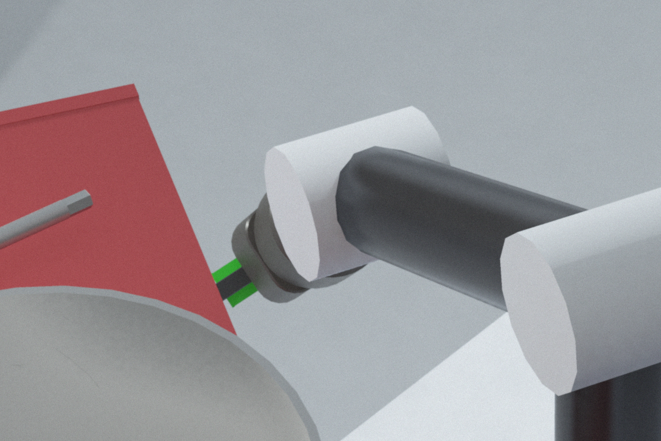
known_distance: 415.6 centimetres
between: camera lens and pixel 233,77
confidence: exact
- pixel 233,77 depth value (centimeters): 415.6
